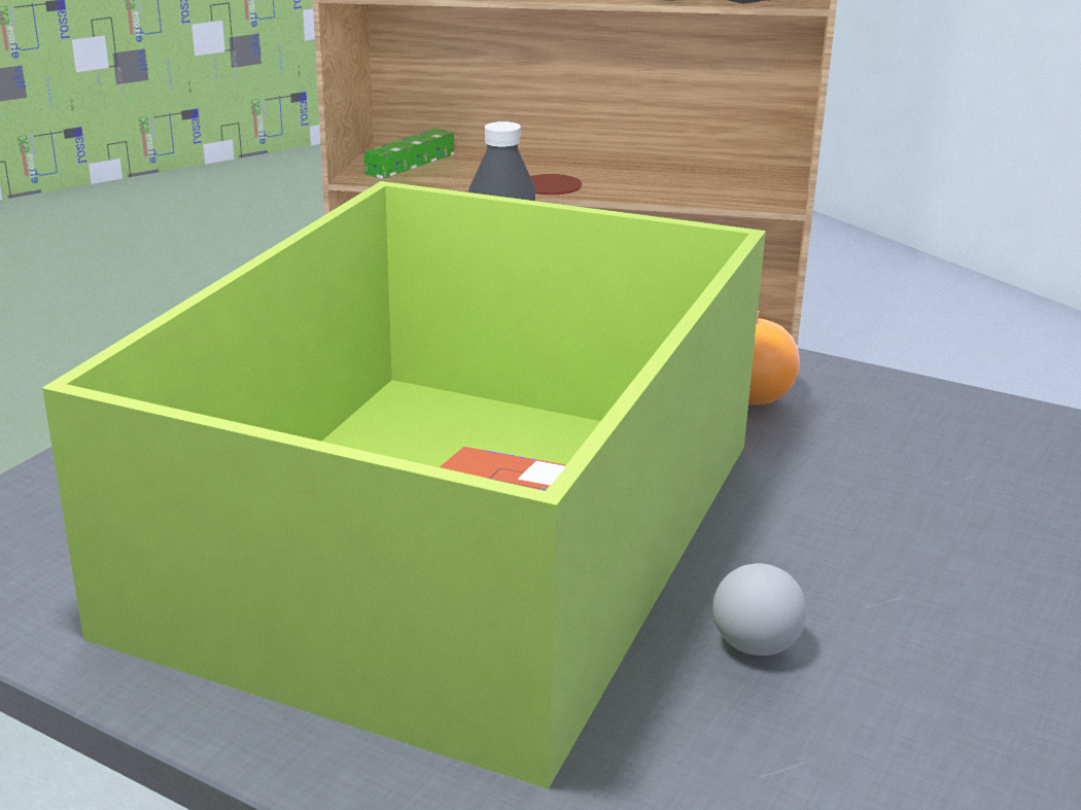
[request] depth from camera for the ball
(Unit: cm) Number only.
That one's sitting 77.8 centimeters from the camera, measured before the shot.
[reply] 77.8
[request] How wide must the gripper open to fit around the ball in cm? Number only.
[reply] 5.2
